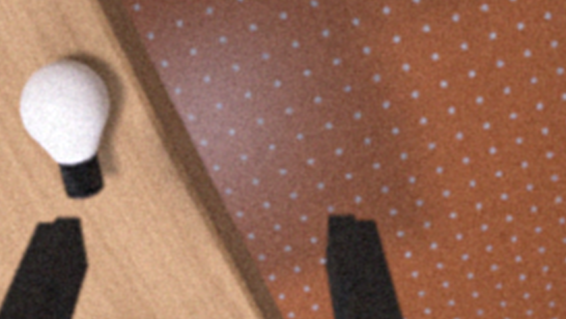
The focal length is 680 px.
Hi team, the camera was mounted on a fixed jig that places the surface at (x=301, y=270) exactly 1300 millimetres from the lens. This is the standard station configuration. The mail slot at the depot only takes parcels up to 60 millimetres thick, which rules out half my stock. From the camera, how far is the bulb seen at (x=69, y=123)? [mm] The camera is 185 millimetres from the bulb seen at (x=69, y=123).
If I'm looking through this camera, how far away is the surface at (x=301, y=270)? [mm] 1300 millimetres, going by the figure you gave.
